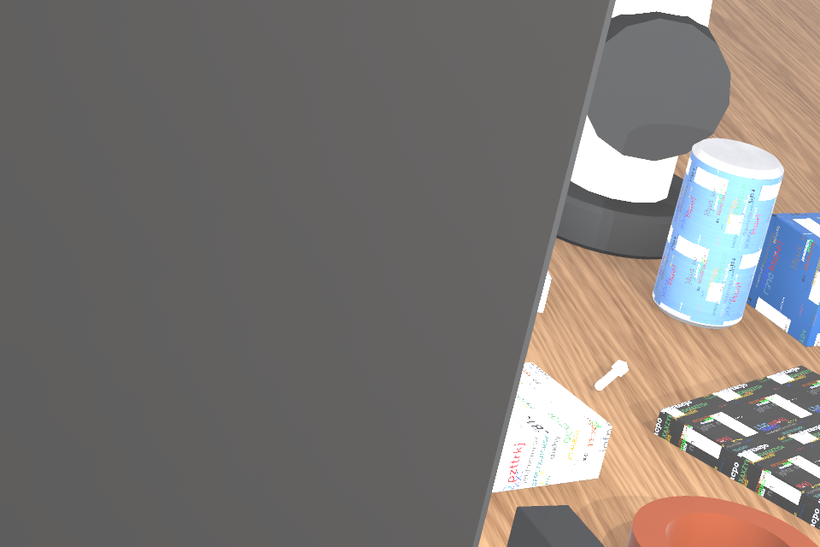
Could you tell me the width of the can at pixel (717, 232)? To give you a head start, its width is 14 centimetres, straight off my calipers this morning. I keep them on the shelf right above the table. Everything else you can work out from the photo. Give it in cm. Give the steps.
Real size = 14.0 cm (your figure)
No estimate is needed, so the answer is 14.0 cm.
